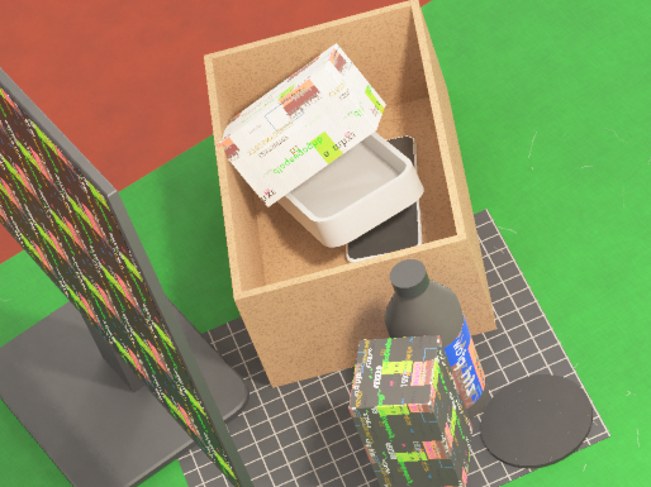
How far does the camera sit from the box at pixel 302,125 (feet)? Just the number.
8.3
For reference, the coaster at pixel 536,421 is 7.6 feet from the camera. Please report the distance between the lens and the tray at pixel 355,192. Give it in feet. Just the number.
8.1
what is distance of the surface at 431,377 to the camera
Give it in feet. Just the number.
7.3
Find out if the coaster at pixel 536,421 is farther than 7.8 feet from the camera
no
